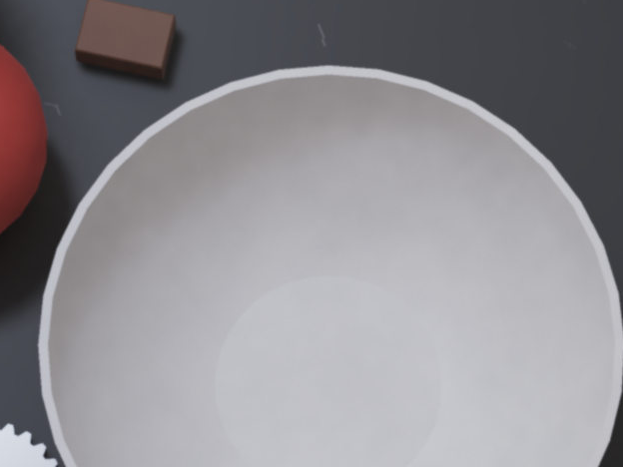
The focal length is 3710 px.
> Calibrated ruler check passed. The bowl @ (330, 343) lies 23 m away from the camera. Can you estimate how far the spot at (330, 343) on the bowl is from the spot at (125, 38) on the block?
approximately 0.13 m
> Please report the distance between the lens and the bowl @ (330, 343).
23 m can't be right. It looks like about 1.28 m.
